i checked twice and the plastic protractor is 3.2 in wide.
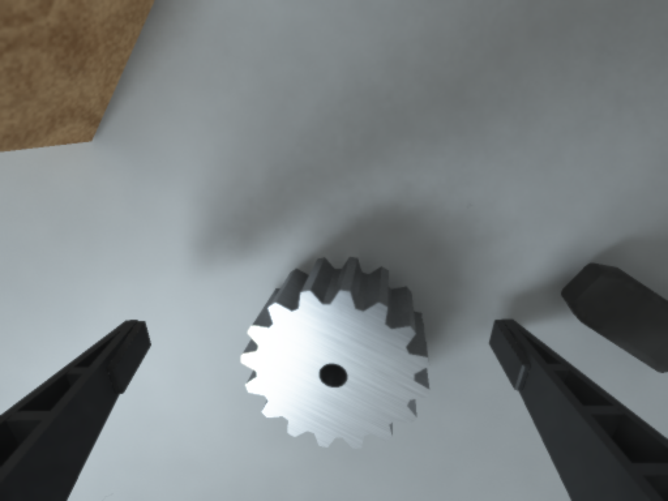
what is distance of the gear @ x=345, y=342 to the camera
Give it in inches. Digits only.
3.8
